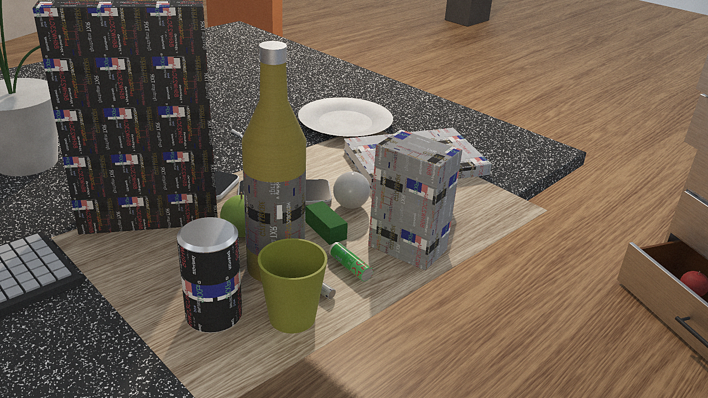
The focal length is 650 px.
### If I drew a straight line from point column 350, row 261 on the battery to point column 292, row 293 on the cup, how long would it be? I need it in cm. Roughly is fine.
It's about 15 cm.

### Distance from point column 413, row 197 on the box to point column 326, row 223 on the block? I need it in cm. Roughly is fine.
Roughly 14 cm.

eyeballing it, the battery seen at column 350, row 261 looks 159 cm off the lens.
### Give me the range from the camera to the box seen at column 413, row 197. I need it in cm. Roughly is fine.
The depth is 83 cm.

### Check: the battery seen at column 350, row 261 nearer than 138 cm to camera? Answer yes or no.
yes

